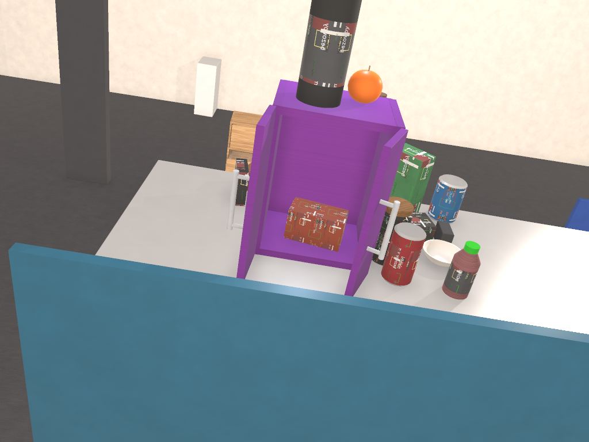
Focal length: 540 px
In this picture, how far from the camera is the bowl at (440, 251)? Close to 126.7 centimetres.
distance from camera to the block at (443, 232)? Looks like 127.2 centimetres.
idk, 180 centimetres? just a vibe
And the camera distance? Close to 127.2 centimetres.
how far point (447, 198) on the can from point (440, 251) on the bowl approx 16.9 centimetres
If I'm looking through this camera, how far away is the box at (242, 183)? About 128.2 centimetres.
